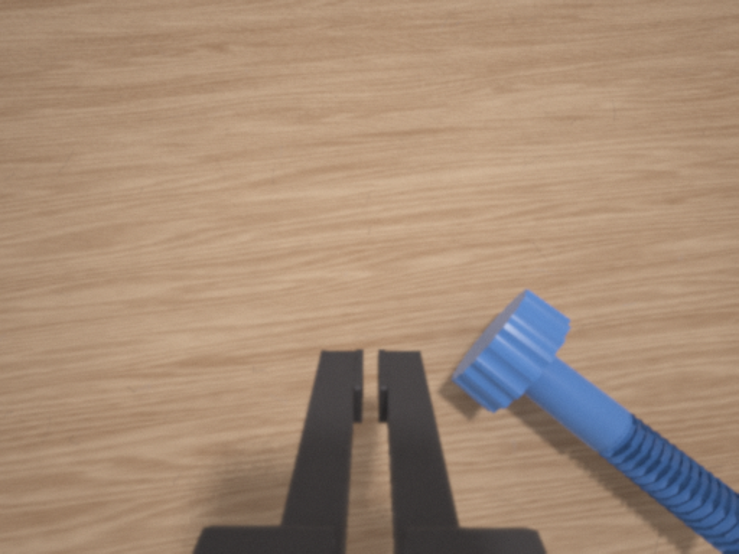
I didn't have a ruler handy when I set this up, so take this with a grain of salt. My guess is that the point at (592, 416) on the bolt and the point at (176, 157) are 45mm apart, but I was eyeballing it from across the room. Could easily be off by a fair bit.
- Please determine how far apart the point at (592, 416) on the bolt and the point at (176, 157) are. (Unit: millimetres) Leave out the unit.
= 245
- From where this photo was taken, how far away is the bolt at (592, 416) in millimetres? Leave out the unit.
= 120
